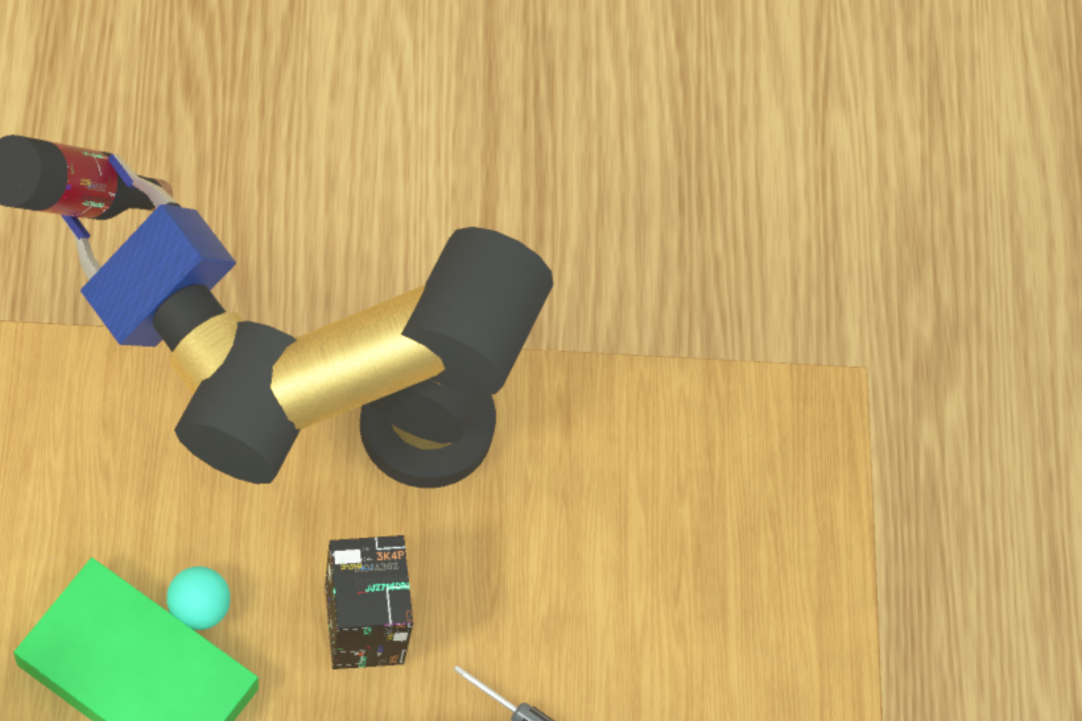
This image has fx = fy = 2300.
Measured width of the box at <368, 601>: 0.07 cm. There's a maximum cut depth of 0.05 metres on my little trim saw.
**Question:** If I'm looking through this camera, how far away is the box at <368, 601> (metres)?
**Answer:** 1.94 metres

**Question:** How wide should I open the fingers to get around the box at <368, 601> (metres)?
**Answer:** That 0.07 cm doesn't fit this picture. I'd estimate 0.07 metres.

